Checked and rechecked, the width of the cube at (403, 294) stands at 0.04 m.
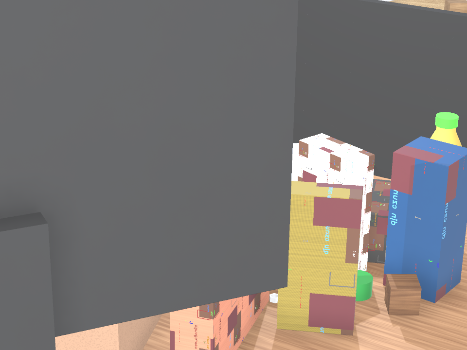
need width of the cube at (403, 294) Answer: 0.04 m
